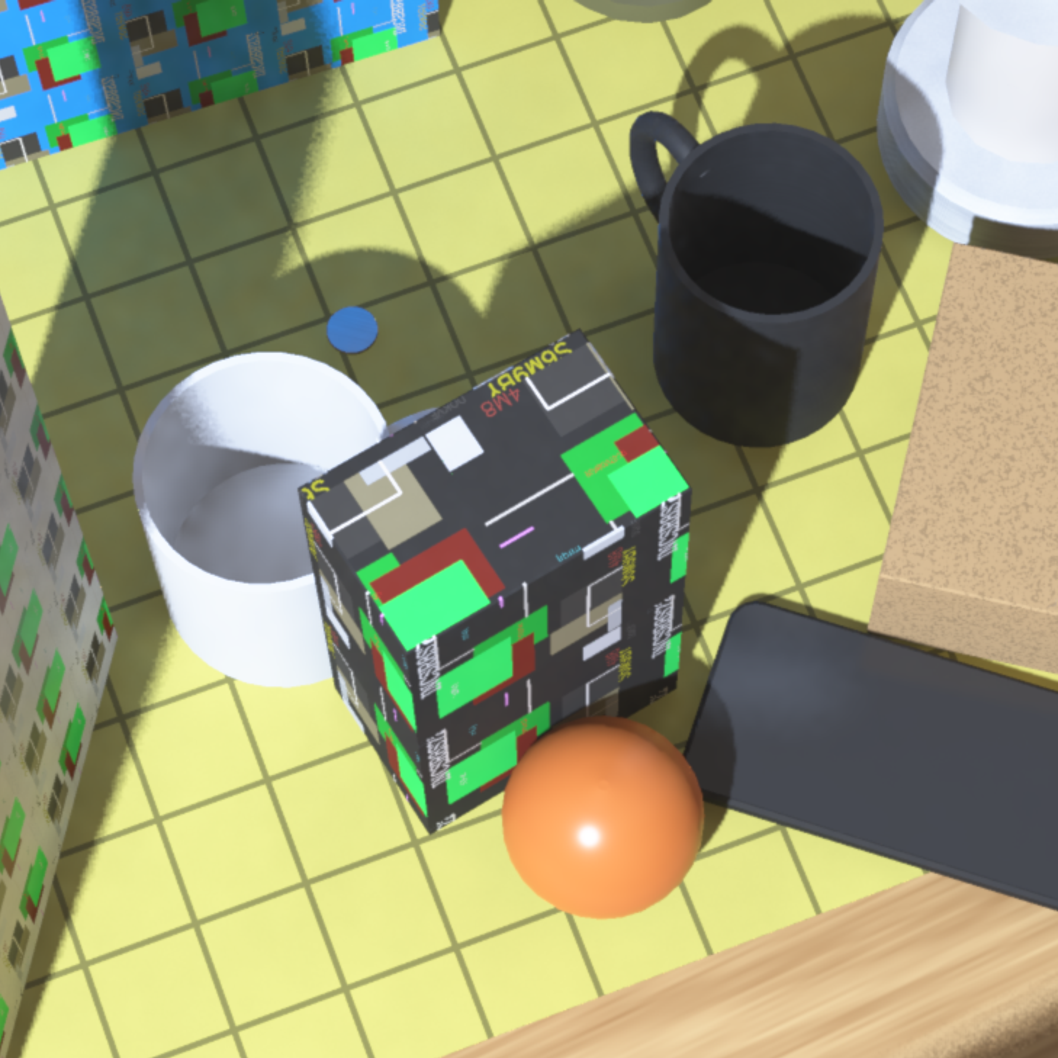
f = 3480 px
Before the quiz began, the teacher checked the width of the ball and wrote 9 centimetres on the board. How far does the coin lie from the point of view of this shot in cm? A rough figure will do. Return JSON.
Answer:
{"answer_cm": 171}
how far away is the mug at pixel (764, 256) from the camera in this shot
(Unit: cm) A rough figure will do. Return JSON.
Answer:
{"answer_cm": 172}
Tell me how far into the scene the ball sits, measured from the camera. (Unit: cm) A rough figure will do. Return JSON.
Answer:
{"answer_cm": 153}
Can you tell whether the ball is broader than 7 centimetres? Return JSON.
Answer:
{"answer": true}
